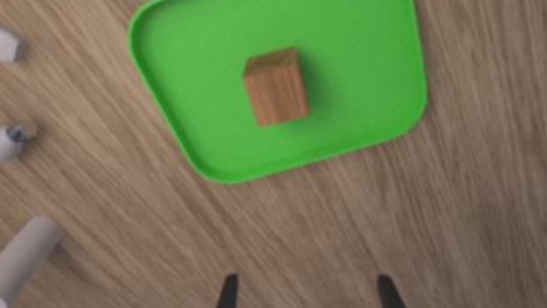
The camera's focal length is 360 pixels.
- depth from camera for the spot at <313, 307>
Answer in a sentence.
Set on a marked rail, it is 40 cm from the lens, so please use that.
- The range from the camera to the spot at <313, 307> is 40 cm.
